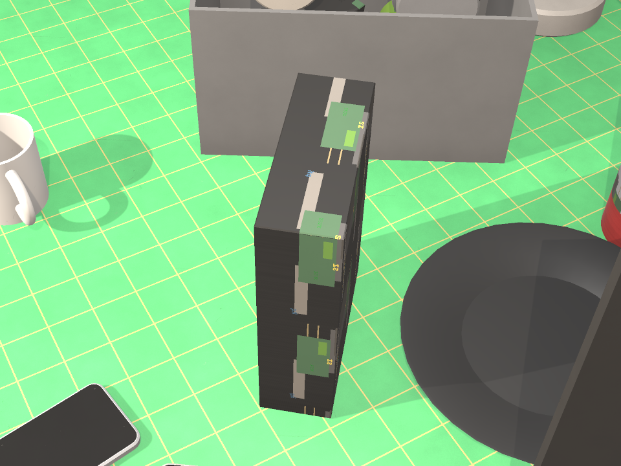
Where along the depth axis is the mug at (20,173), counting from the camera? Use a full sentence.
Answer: Measured from the camera, the mug at (20,173) is 84.5 centimeters away.
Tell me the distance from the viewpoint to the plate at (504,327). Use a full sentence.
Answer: The distance between the lens and the plate at (504,327) is 81.1 centimeters.
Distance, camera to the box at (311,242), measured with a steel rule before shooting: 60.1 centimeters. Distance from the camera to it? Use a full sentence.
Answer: In camera coordinates, the box at (311,242) has a depth of 60.1 centimeters.
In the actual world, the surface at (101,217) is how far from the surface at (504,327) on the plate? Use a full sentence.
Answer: As the crow flies, the surface at (504,327) on the plate to the surface at (101,217) is 37.7 centimeters.
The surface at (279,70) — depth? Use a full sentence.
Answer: The distance from the camera to the surface at (279,70) is 86.8 centimeters.
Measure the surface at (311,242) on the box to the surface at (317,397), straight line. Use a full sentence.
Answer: The Euclidean distance from the surface at (311,242) on the box to the surface at (317,397) measures 17.8 centimeters.
